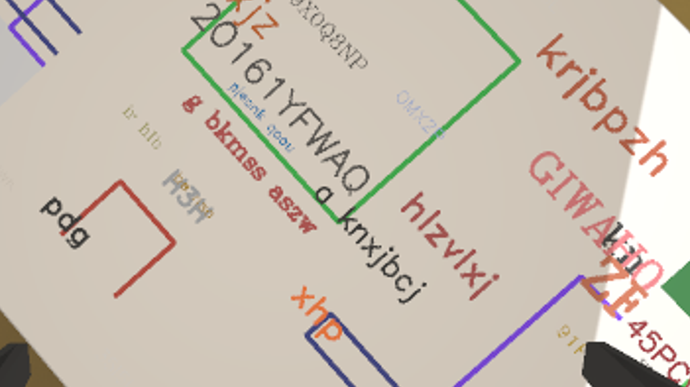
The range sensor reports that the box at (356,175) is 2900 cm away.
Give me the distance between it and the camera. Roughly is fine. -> Roughly 17 cm. The 2900 cm figure must have the wrong number or unit.
